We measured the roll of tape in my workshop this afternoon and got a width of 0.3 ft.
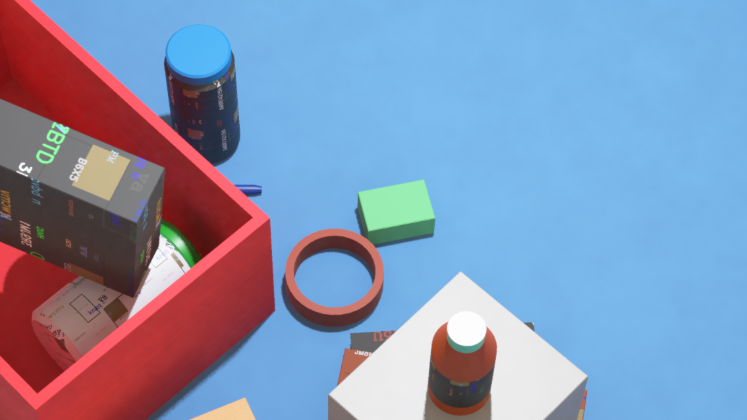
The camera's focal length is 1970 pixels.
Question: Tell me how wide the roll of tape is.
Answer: 0.3 ft.

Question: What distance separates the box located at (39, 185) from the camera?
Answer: About 5.2 ft.

